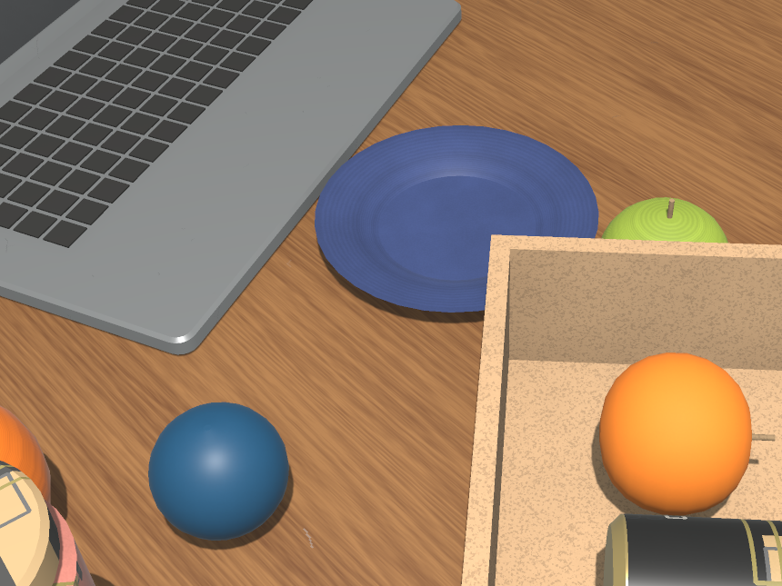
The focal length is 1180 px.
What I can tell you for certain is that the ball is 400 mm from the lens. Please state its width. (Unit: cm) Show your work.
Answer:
Depth = 40.0 cm (from the question)
Endpoints: (148, 471), (288, 471)
Size in the image = 288 − 148 = 140 px
True size = depth × size in the image ÷ focal length = 40.0 × 140 ÷ 1180 = 4.7 cm
